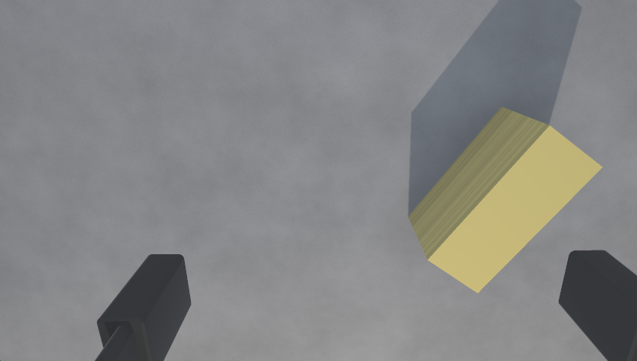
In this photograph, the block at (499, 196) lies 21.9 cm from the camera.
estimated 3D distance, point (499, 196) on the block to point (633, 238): 15.2 cm
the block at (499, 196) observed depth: 21.9 cm
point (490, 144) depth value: 24.7 cm
